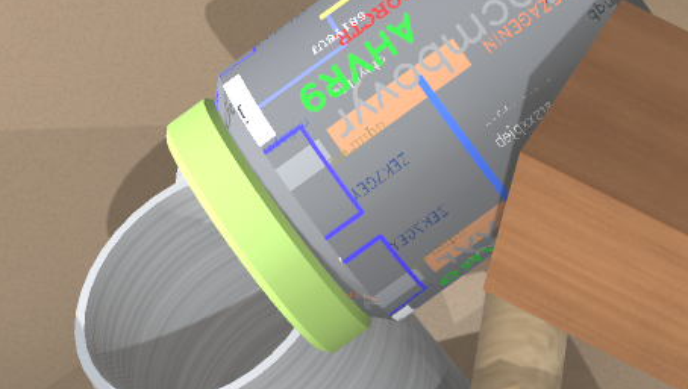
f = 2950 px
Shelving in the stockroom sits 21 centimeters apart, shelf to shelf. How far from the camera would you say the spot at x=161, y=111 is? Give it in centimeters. 89.2 cm
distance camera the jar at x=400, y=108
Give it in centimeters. 70.4 cm
